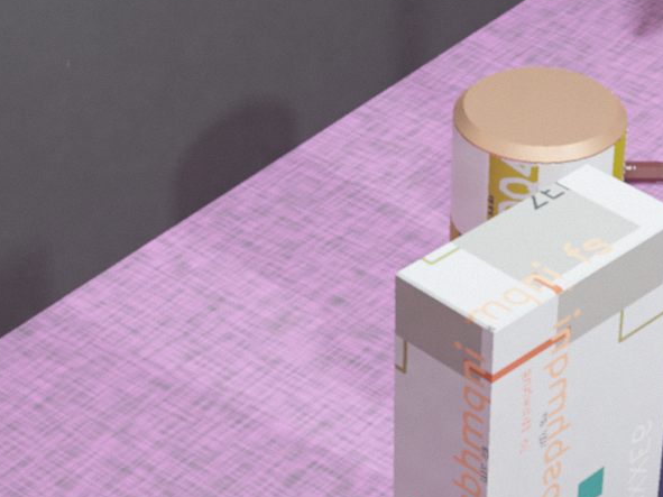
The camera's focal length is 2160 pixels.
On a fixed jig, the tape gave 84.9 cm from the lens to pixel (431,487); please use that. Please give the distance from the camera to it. The stated value is 84.9 cm.
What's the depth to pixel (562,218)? That's 83.6 cm.
